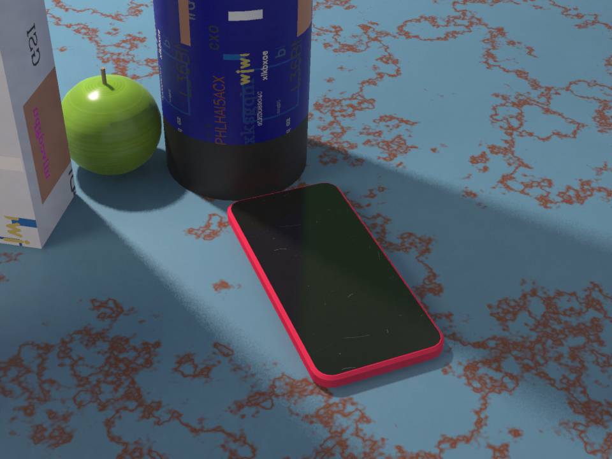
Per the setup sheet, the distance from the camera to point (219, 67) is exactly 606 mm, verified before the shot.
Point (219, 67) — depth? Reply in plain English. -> The distance from the camera to point (219, 67) is 606 mm.
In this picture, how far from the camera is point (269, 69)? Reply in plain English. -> Point (269, 69) is at a depth of 615 mm.
